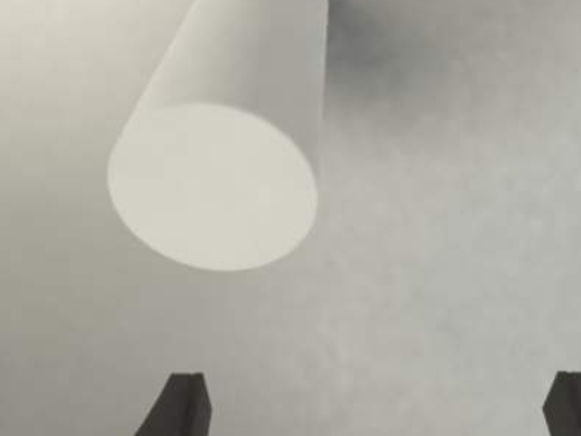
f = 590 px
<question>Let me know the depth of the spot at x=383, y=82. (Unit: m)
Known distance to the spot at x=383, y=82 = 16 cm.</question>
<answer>0.16</answer>
